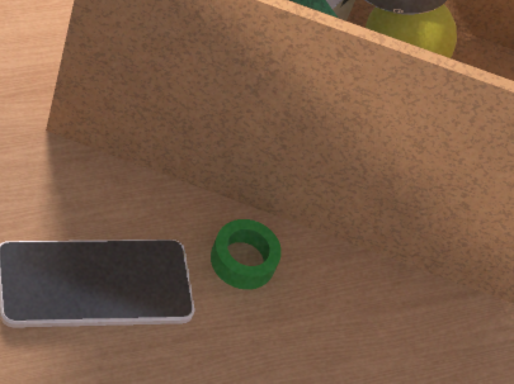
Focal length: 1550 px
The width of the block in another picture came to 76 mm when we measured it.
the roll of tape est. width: 48 mm.
